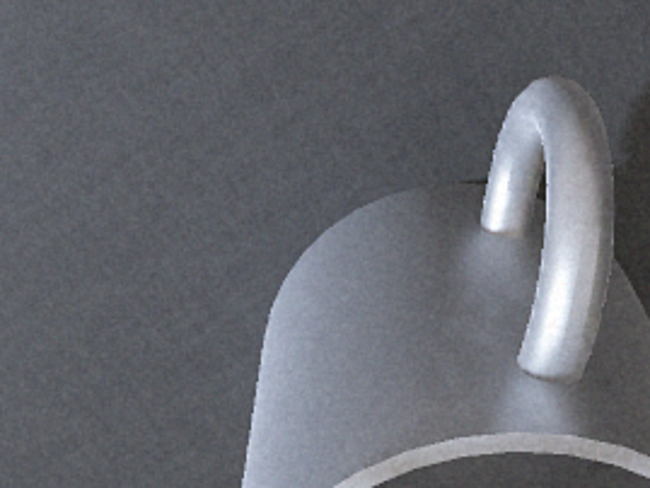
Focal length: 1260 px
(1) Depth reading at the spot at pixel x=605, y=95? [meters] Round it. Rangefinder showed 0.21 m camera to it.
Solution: 0.21 m
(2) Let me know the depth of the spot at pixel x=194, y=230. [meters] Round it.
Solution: approx. 0.22 m
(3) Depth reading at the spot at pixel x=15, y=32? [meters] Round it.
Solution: approx. 0.21 m
